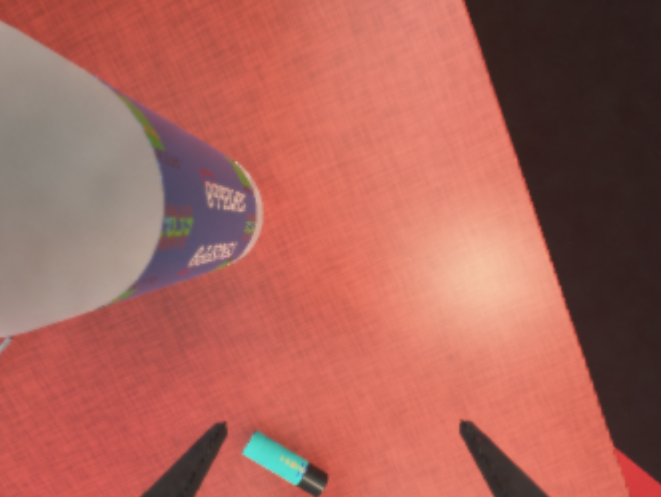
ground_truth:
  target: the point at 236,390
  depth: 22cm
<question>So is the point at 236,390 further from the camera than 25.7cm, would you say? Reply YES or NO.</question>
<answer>NO</answer>
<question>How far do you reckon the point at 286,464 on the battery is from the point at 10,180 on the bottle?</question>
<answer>19.6cm</answer>
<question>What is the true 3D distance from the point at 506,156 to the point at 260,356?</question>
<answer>It comes to 17.1cm.</answer>
